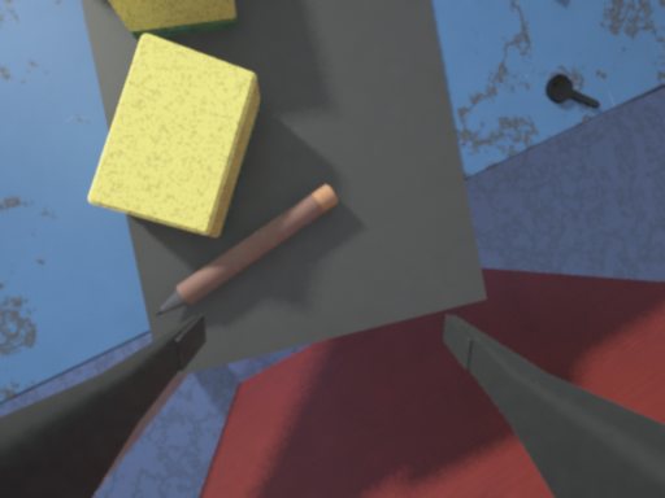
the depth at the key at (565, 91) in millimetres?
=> about 224 millimeters
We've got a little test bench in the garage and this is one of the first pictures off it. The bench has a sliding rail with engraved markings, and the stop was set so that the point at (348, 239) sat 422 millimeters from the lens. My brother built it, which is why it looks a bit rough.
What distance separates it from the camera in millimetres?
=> 422 millimeters
